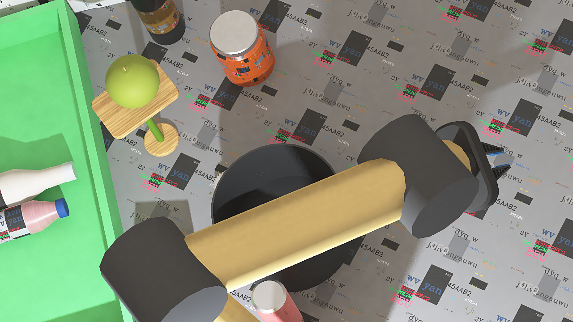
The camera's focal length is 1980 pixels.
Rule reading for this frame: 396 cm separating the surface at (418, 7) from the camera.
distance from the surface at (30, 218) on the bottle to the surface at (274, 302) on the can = 58 cm.
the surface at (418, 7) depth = 396 cm.
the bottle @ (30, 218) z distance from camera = 388 cm.
